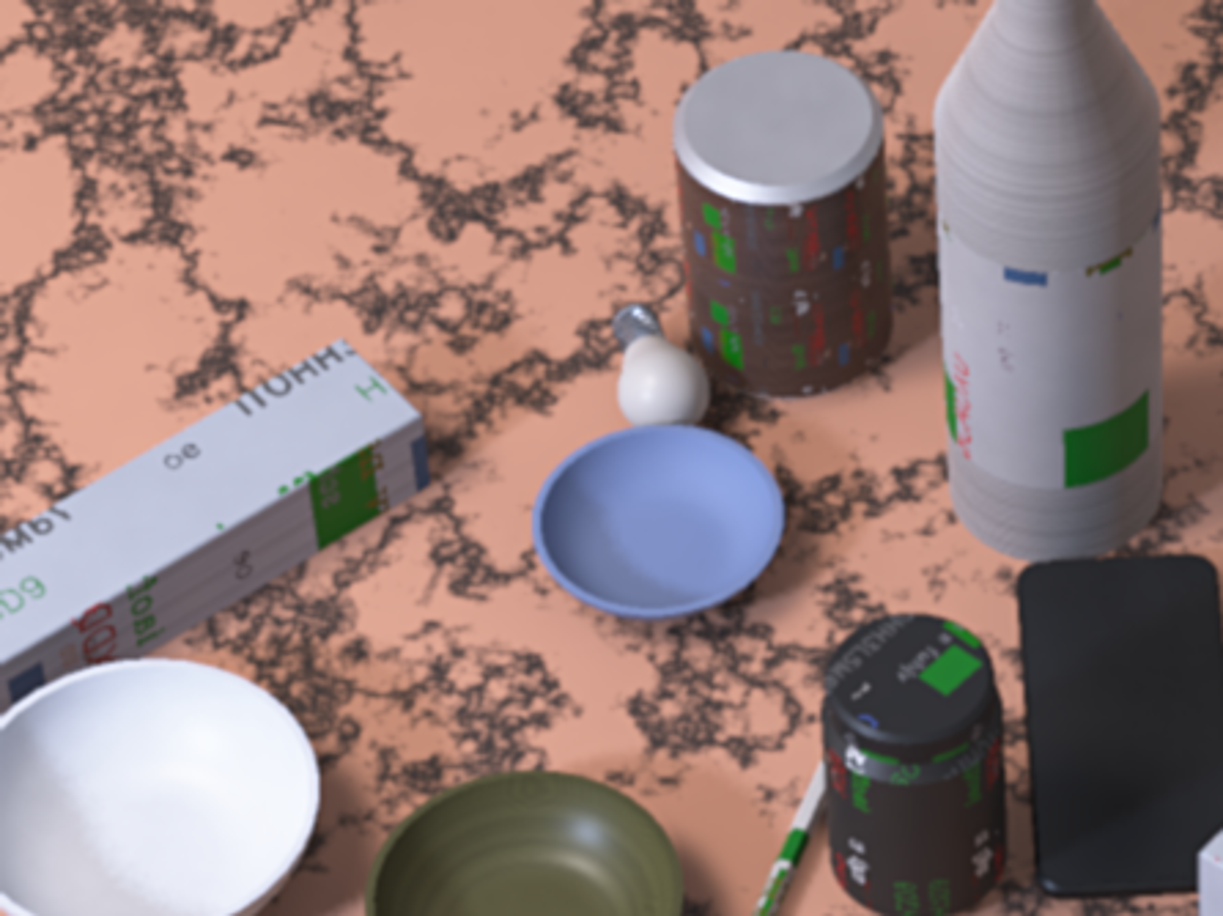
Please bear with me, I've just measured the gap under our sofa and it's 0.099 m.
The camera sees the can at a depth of 2.35 m.
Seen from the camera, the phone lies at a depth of 2.33 m.
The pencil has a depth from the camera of 2.28 m.
